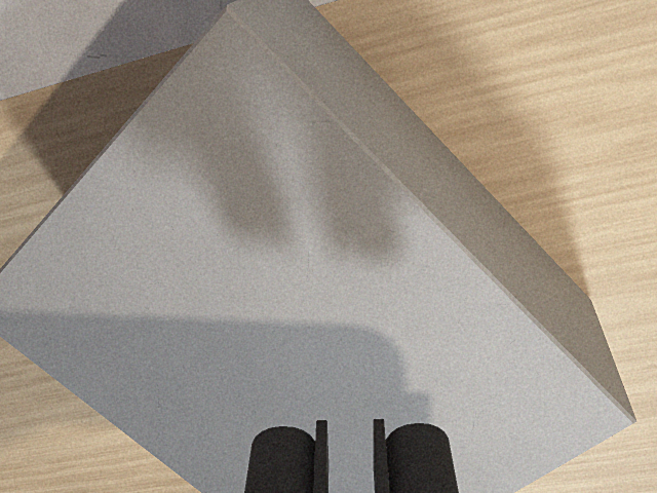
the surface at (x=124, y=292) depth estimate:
16 cm
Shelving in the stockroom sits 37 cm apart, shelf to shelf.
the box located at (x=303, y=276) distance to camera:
15 cm
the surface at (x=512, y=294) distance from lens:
15 cm
